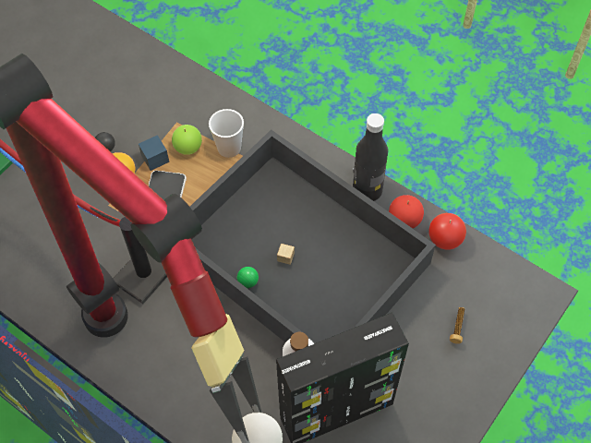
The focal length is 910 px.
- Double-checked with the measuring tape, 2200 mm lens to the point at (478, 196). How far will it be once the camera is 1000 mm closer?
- 1200 mm
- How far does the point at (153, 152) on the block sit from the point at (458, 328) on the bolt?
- 549 mm
